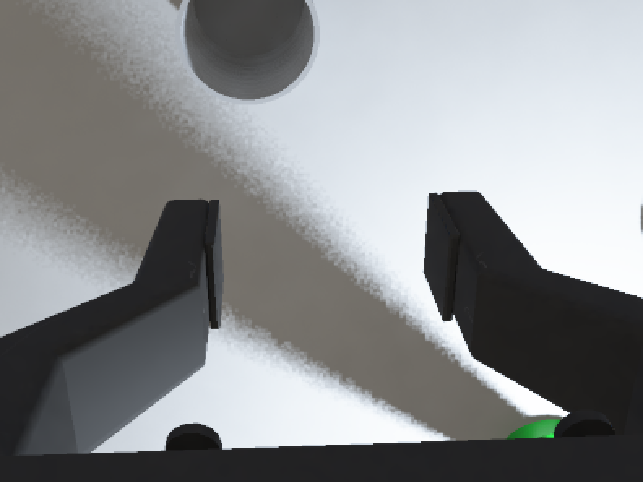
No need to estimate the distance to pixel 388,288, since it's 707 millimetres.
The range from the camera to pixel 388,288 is 707 millimetres.
